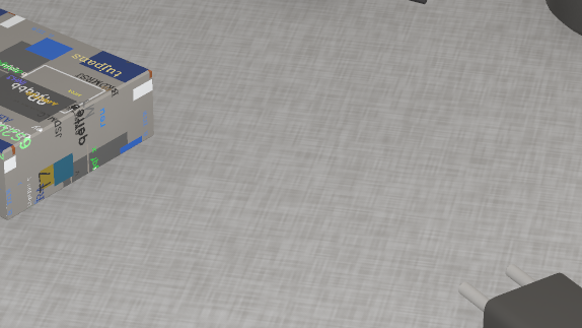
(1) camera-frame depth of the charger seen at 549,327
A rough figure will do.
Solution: 77 cm
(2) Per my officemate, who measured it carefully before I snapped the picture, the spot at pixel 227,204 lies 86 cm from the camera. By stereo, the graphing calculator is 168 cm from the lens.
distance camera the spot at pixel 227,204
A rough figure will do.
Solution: 86 cm
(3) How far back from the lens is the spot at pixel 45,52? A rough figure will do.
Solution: 90 cm
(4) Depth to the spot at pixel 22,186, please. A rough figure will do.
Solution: 85 cm
